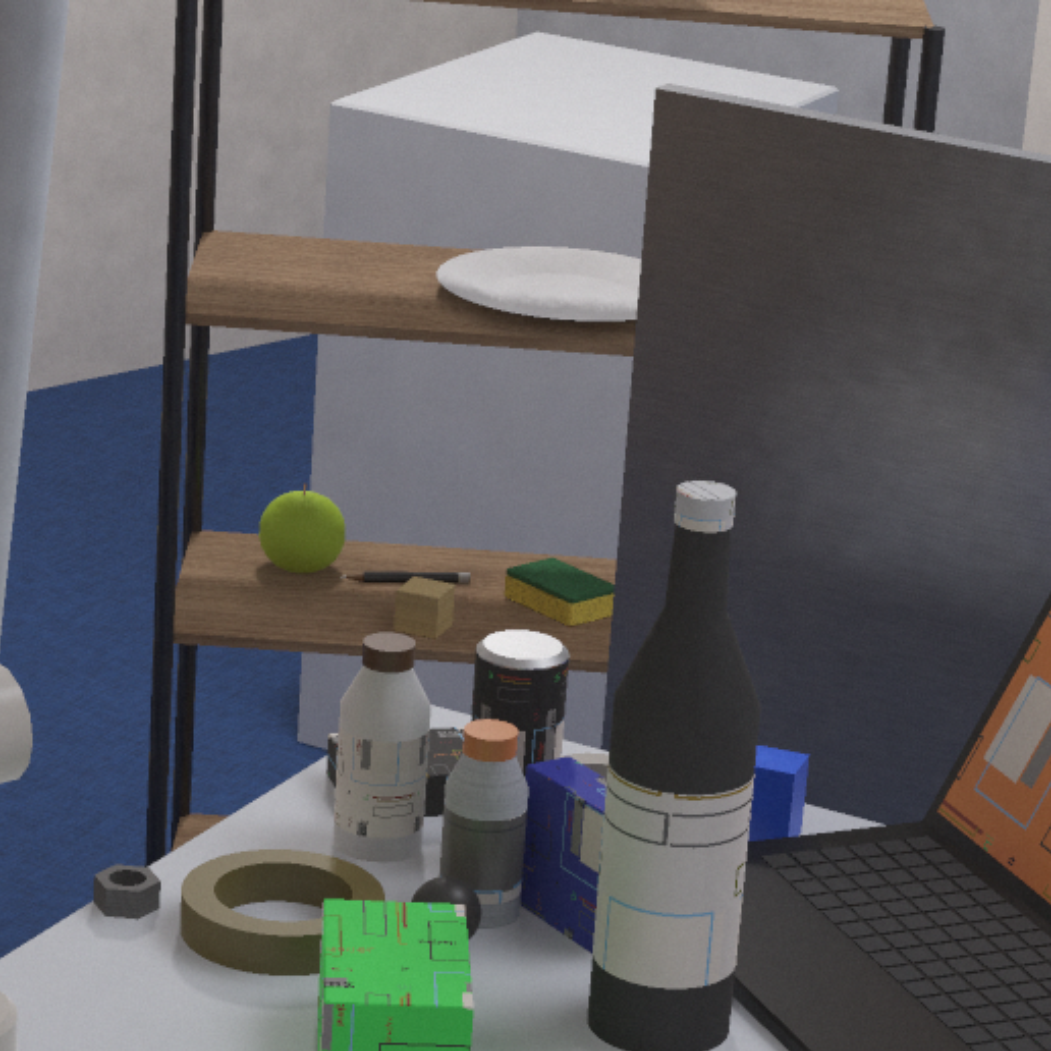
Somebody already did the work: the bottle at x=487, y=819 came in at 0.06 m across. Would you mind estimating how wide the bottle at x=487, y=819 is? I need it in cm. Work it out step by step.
Physical size: about 6.0 cm, as given
There's nothing to calculate: the width is 6.0 cm.
